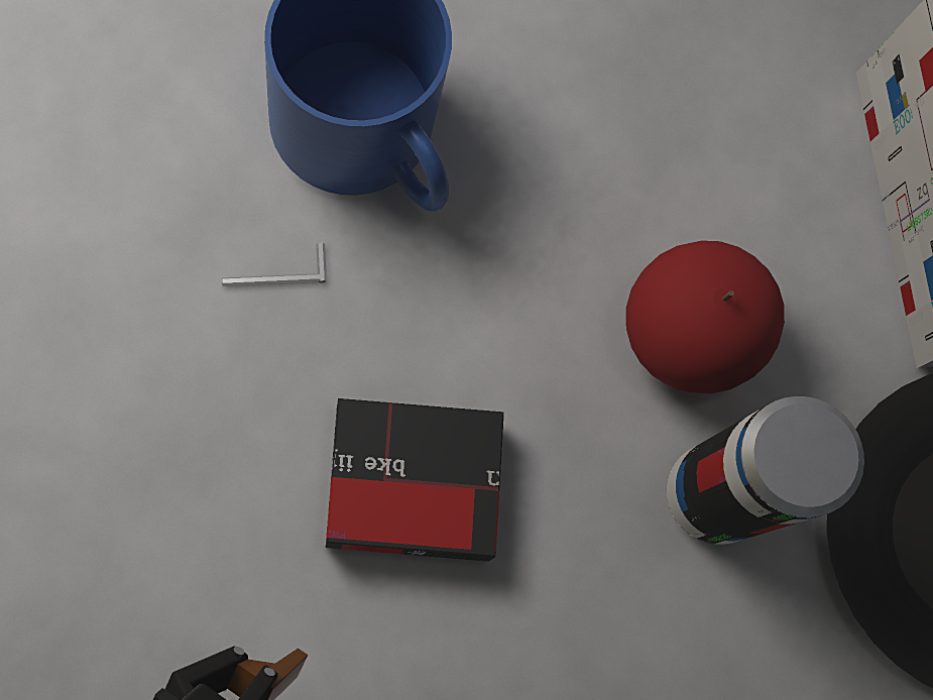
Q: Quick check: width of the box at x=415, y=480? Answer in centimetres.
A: 8.5
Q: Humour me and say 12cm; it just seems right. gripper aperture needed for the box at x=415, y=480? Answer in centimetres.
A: 8.5
